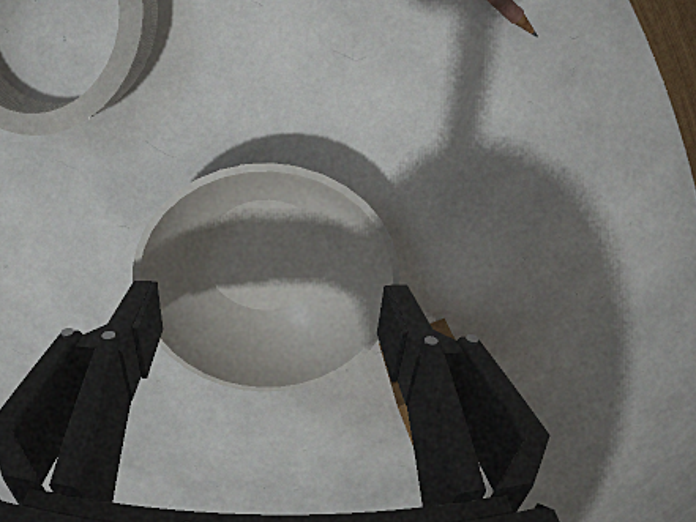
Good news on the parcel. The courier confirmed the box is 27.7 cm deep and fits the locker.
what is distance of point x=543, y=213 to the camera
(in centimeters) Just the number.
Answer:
23.3
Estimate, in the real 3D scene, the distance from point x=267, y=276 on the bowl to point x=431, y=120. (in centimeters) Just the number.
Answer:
10.5
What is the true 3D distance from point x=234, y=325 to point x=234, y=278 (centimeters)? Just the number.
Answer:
2.4
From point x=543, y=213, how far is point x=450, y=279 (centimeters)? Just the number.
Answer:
6.1
